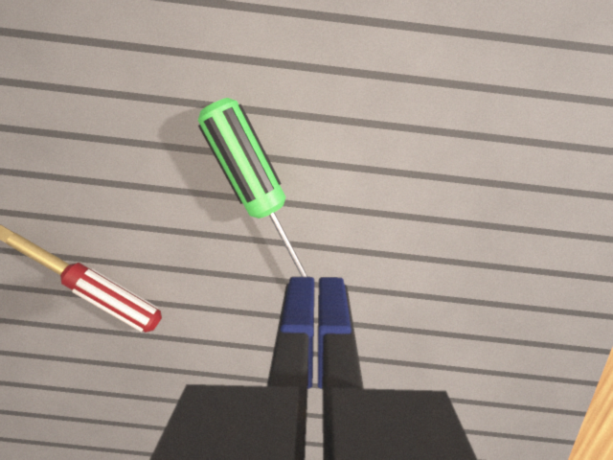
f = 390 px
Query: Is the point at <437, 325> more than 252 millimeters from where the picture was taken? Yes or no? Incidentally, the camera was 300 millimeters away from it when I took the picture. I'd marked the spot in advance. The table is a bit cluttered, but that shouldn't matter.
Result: Yes
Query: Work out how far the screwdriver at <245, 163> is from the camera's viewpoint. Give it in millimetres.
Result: Depth: 239 millimeters.
